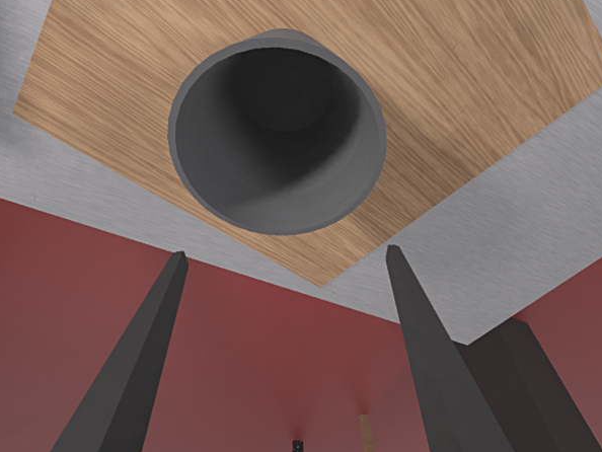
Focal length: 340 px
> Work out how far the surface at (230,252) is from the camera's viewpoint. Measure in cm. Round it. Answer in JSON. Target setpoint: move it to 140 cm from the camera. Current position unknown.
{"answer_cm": 31}
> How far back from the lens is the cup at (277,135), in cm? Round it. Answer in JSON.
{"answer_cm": 22}
